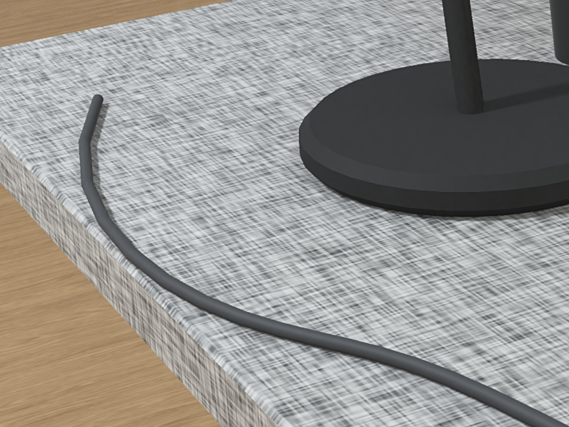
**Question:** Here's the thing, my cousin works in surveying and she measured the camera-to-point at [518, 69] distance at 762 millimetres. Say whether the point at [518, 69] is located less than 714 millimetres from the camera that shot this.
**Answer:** Nope

